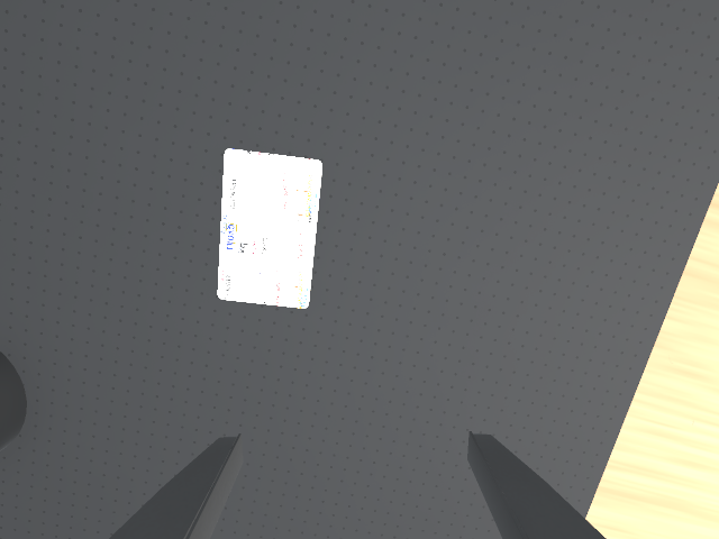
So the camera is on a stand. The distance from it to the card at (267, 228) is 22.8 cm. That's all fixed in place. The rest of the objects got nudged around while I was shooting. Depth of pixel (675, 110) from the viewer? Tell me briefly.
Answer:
That's 22 cm.
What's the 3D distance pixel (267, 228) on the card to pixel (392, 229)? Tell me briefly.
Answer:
Straight line: 8.6 cm.
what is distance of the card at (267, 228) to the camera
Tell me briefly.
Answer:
According to the information above, 22.8 cm.
